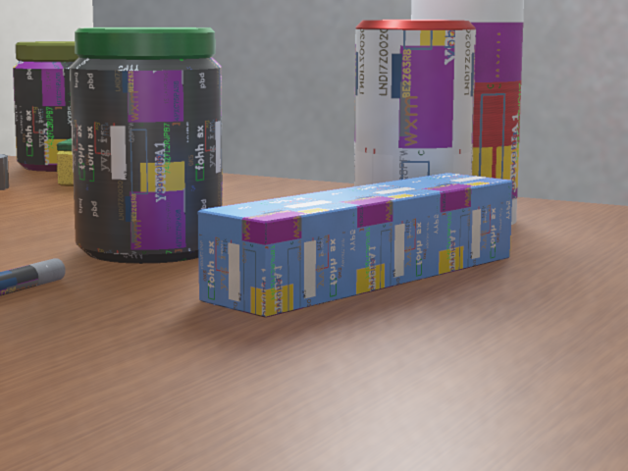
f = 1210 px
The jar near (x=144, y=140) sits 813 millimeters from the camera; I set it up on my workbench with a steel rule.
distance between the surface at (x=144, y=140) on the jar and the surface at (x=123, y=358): 242 millimeters
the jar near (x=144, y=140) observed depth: 813 millimeters
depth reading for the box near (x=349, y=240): 732 millimeters
